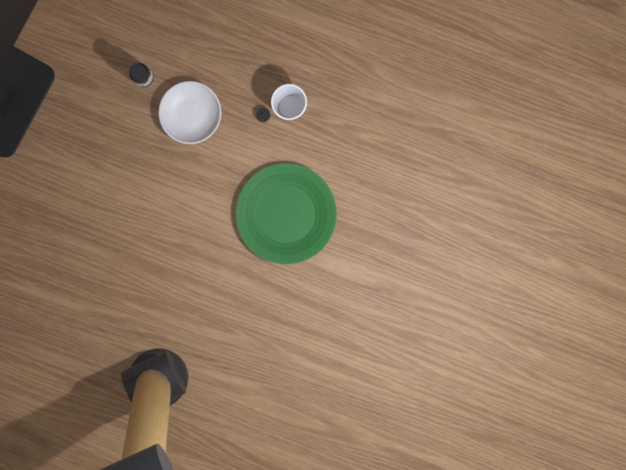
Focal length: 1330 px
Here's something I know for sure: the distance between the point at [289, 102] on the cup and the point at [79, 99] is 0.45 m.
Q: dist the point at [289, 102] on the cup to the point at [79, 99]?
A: 0.45 m
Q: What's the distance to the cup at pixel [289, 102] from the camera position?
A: about 2.84 m
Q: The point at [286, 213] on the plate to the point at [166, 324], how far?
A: about 0.35 m
